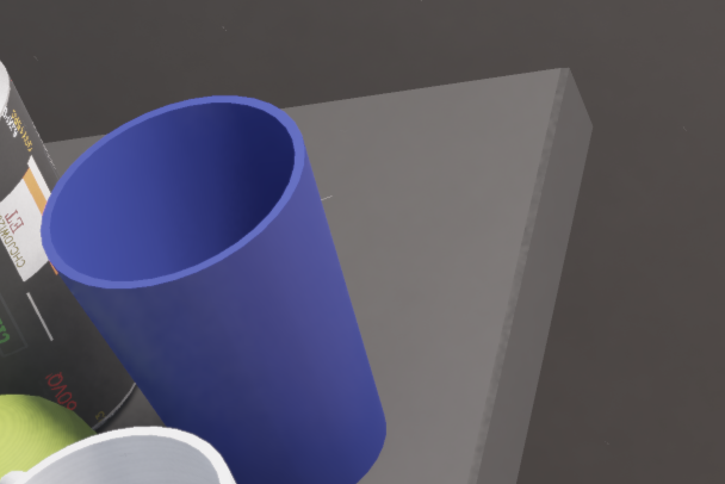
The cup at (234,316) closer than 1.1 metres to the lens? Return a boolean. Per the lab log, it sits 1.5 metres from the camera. false
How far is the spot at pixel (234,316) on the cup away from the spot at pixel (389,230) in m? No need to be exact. 0.2 metres
